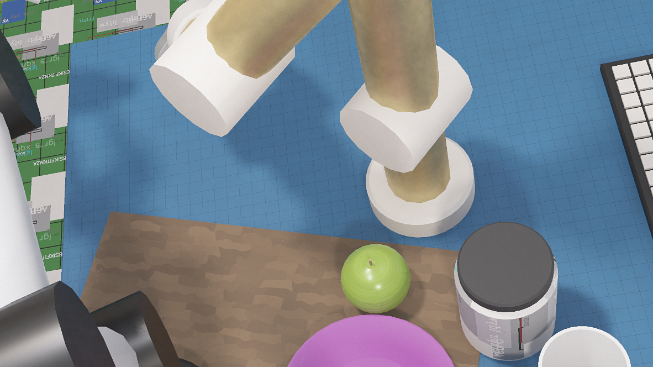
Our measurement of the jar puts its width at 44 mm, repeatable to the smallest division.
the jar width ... 44 mm
